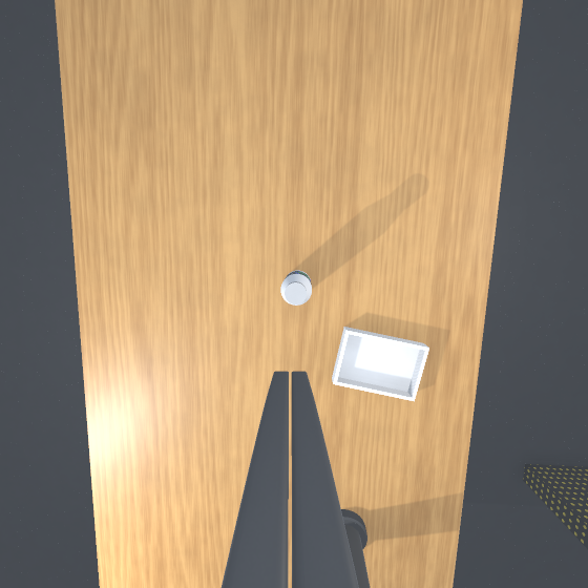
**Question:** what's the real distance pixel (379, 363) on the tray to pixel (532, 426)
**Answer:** 151.4 cm

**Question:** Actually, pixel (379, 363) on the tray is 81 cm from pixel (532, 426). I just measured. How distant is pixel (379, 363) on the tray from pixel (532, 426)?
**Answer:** 81 cm

